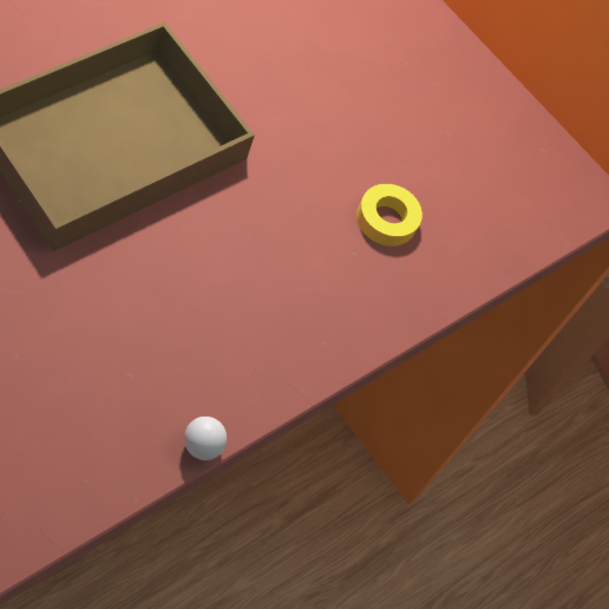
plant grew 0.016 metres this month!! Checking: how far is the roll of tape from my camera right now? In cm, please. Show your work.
Real size: about 5.9 cm
Opposite edges: (361, 200), (416, 228)
Size in pixels = sqrt((416 - 361)^2 + (228 - 200)^2) = 62 px
Focal length: about 1260 px
Distance from the camera = focal length * real size / size in pixels = 1260 * 5.9 / 62 = 119.9 cm
